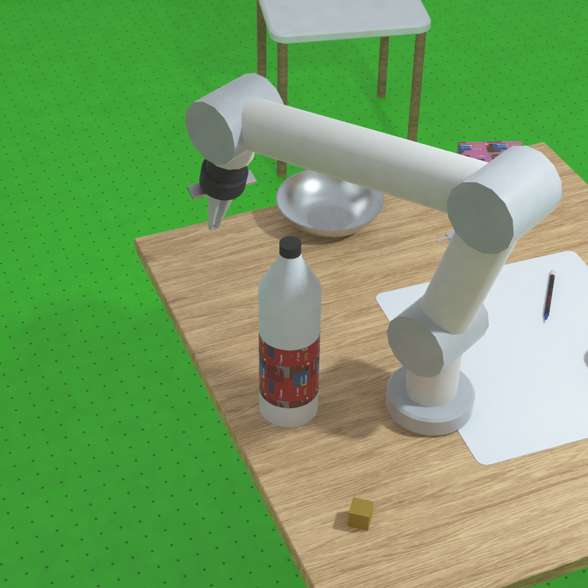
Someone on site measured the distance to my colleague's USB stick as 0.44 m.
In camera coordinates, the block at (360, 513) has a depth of 1.67 m.
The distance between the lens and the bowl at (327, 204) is 2.24 m.
